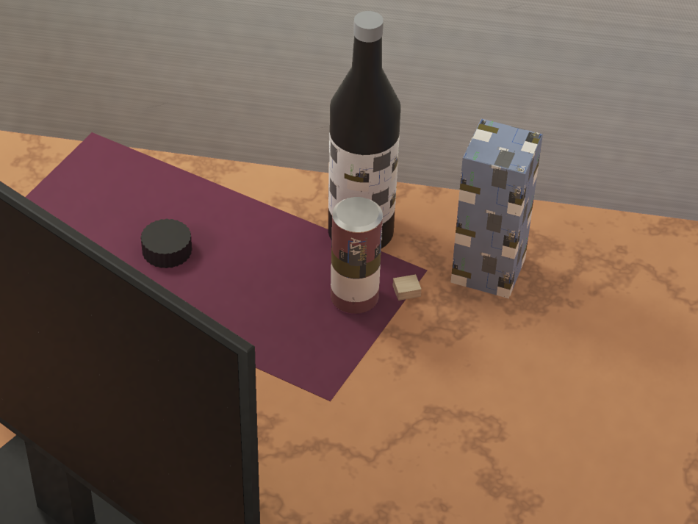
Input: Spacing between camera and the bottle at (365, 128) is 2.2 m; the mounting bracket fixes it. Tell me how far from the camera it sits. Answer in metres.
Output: 2.2
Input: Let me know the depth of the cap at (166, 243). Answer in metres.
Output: 2.33
